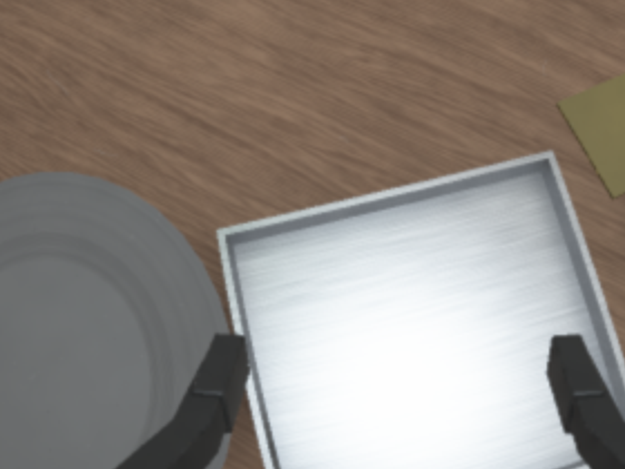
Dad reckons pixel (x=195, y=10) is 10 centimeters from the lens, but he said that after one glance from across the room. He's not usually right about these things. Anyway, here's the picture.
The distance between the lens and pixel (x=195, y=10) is 46 centimeters.
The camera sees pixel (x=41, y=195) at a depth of 41 centimeters.
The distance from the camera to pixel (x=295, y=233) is 40 centimeters.
